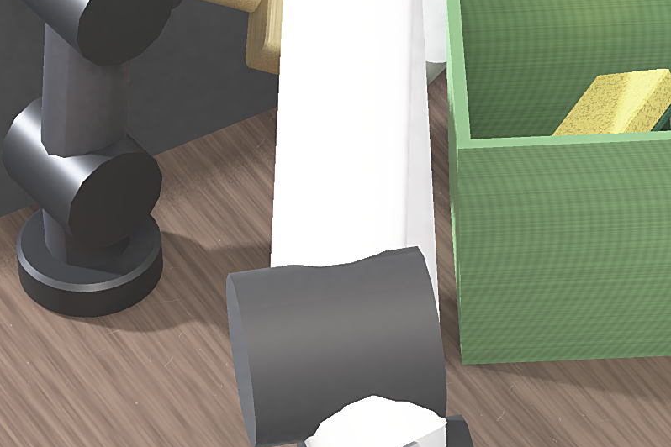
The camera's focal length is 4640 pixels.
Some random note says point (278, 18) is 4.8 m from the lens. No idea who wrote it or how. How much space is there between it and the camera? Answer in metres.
approximately 3.64 m
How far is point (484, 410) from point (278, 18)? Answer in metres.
approximately 0.36 m
